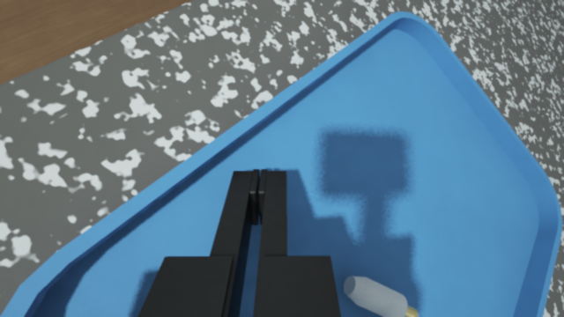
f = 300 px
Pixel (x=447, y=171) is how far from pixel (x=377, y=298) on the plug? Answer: Roughly 10.3 cm.
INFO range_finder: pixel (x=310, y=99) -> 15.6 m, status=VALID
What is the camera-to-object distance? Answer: About 15.6 cm, going by the photo. Is 15.6 m a typo?
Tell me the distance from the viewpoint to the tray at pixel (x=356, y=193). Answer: Roughly 15.1 cm.
